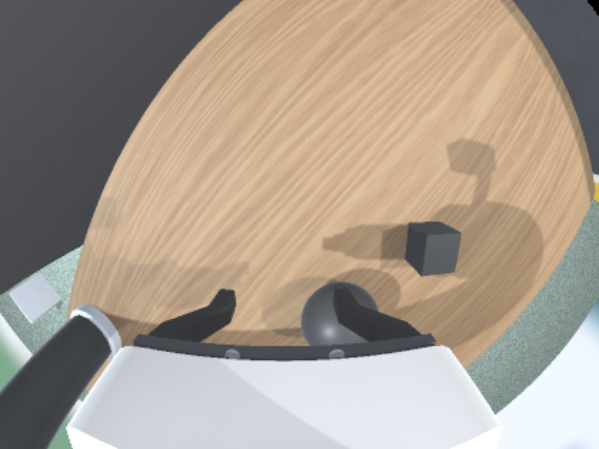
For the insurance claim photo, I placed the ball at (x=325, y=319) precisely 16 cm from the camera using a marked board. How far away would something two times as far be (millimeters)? 320 millimetres
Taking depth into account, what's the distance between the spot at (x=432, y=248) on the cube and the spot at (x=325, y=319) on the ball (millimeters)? 99 millimetres
